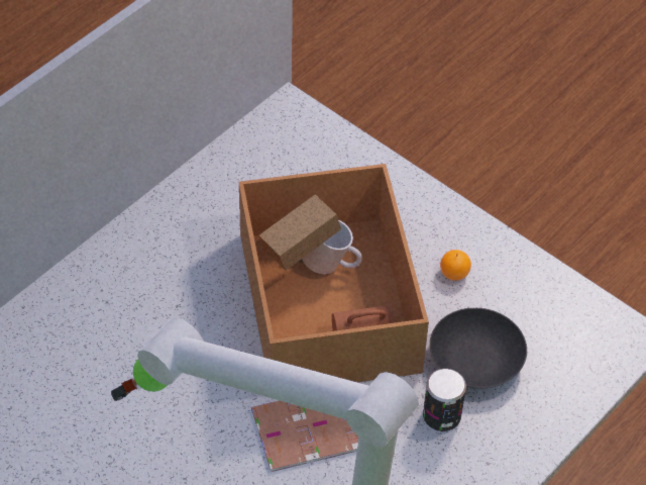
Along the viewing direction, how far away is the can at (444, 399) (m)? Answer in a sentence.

In camera coordinates, the can at (444, 399) has a depth of 3.01 m.

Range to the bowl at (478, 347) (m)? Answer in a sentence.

Measured from the camera, the bowl at (478, 347) is 3.21 m away.

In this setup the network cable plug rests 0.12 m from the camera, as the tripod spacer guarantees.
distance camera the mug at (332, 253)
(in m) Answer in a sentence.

The depth of the mug at (332, 253) is 3.24 m.

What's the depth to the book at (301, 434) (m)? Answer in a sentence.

The z-distance from the camera to the book at (301, 434) is 3.07 m.

